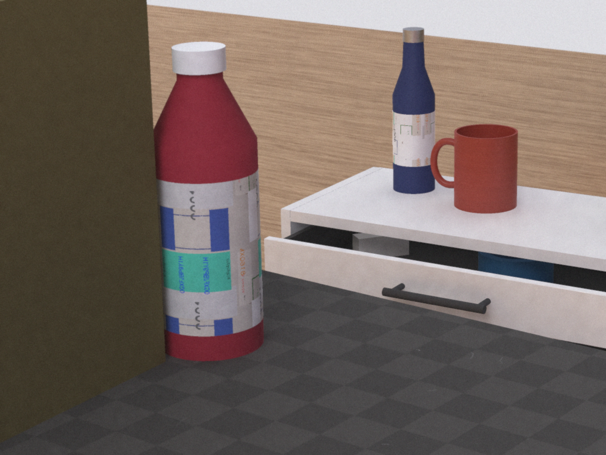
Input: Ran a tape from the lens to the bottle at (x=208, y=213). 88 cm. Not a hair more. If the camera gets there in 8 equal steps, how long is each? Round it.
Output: 11 cm
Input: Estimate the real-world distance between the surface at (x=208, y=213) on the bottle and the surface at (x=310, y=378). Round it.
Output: ~11 cm
